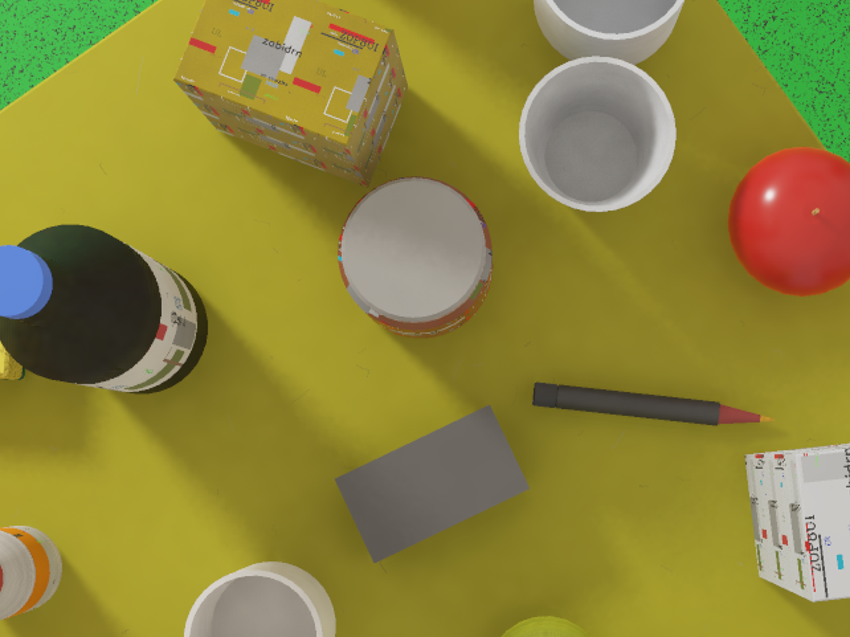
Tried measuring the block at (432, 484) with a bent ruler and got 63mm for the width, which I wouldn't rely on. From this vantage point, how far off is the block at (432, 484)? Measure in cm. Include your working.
Actual size ≈ 5.1 cm
Edge pixels: (411, 441), (451, 525)
Size in the image = √((451 - 411)² + (525 - 441)²) = 93 px
Focal length ≈ 1910 px
Distance = focal length × actual size / size in the image = 1910 × 5.1 / 93 = 104.7 cm
